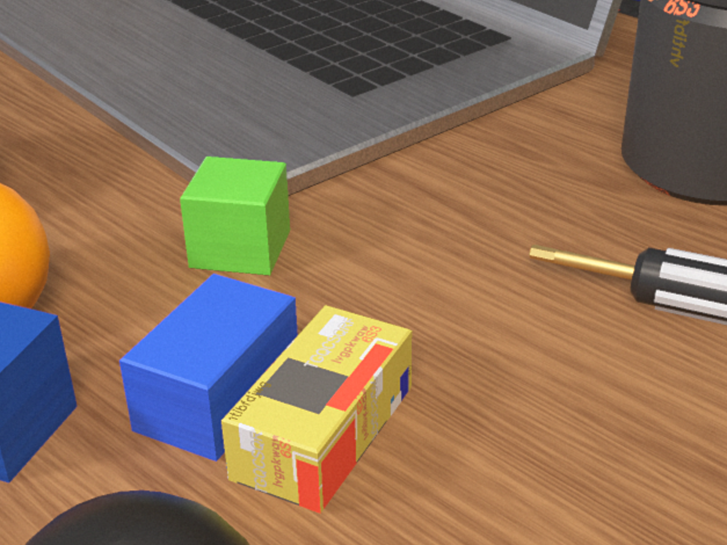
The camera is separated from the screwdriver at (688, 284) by 40.7 centimetres.
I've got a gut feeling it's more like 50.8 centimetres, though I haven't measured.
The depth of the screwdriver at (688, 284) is 40.7 centimetres.
